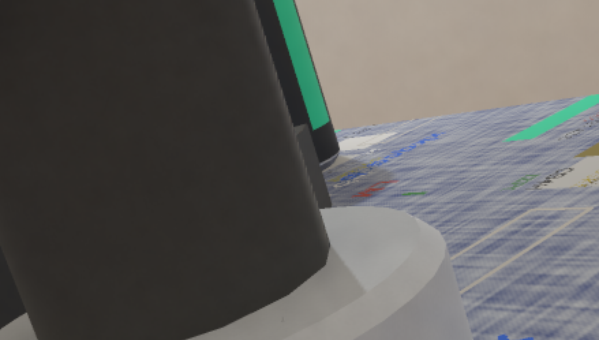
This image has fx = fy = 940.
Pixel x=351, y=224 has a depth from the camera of 8 inches.
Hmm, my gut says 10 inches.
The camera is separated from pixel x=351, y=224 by 8 inches.
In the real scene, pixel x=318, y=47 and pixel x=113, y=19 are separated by 115 inches, point to point.
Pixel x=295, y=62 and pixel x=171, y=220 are 12 inches apart.
